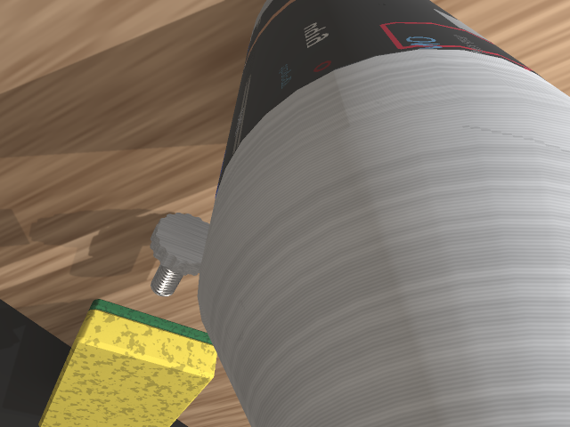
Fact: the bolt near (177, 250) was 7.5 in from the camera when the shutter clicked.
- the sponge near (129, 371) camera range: 9.9 in
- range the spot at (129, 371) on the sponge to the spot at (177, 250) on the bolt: 4.5 in
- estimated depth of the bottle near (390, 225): 1.5 in
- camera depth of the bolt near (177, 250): 7.5 in
